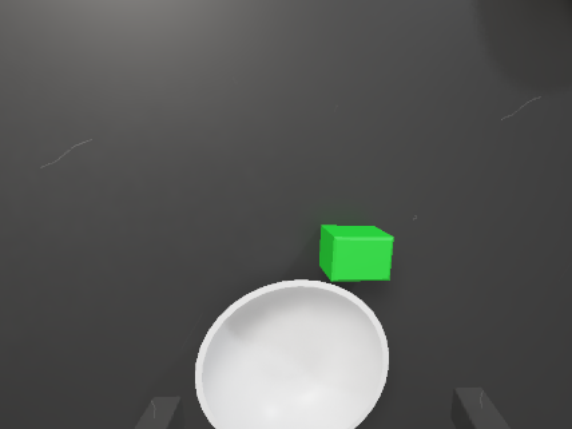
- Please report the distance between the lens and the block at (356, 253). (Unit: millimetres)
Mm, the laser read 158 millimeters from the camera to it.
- 158 millimeters
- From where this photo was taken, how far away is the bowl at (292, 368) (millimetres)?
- ~187 millimeters
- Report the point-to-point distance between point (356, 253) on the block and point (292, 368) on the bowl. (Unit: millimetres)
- ~69 millimeters
